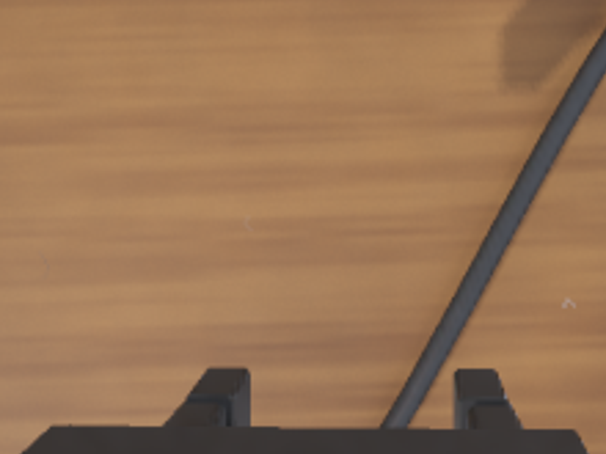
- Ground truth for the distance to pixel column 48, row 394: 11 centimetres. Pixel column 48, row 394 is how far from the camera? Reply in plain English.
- The range from the camera to pixel column 48, row 394 is 11 centimetres.
